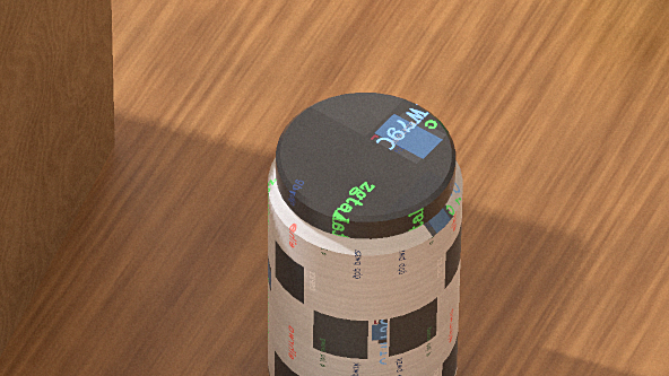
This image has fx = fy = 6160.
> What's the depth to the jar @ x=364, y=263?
9 feet.
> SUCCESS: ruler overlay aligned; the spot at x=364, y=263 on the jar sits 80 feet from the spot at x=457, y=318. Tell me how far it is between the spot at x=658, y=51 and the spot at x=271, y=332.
1 foot.
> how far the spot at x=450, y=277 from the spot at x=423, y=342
0.1 feet.
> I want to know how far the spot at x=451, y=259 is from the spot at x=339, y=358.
0.2 feet.
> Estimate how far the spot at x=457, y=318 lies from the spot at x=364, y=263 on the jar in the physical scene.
It looks closer to 0.3 feet, so I'd double-check that 80 feet.
